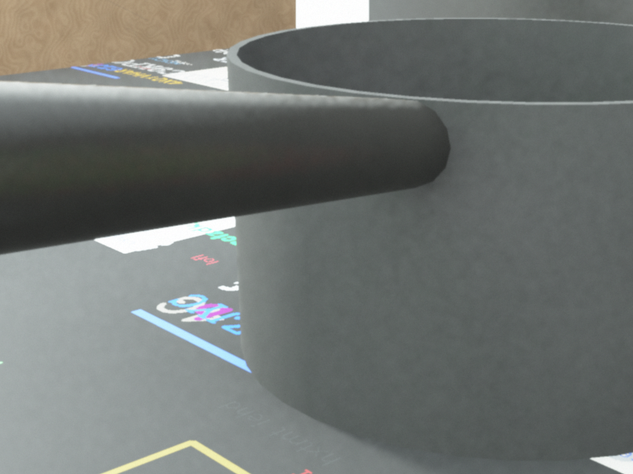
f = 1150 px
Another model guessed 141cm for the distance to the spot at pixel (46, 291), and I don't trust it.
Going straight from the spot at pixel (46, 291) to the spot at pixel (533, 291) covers 21cm.
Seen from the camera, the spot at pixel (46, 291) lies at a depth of 42cm.
